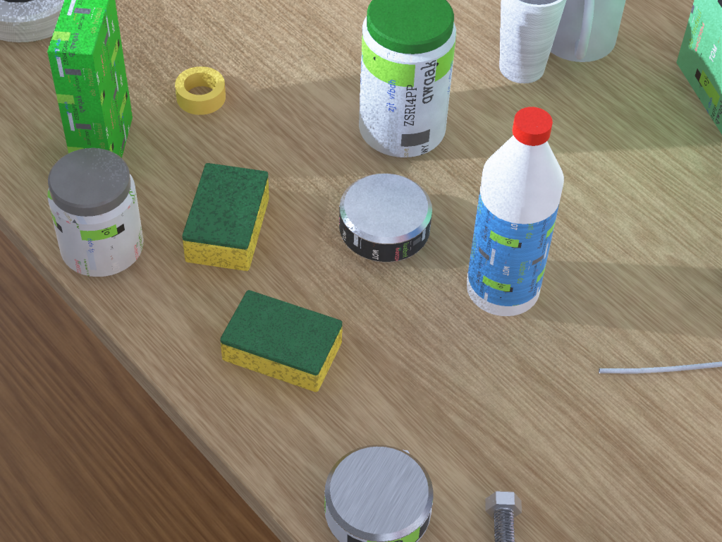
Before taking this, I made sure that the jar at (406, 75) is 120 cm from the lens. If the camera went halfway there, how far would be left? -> 60 cm.
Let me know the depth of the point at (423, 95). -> 122.3 cm.
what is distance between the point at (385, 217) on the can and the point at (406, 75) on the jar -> 12.8 cm.
